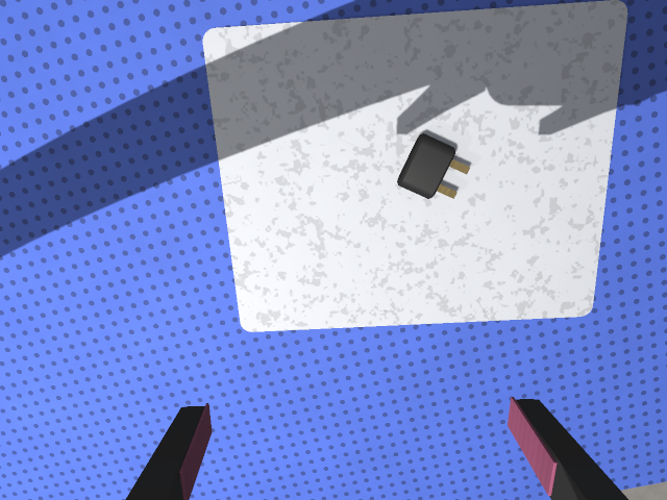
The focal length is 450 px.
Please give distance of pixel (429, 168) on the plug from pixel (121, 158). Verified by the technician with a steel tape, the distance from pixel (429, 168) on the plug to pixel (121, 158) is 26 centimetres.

26 centimetres

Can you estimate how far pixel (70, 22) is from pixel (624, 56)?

about 43.7 centimetres

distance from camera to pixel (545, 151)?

about 37.3 centimetres

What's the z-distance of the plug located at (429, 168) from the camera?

about 36.1 centimetres

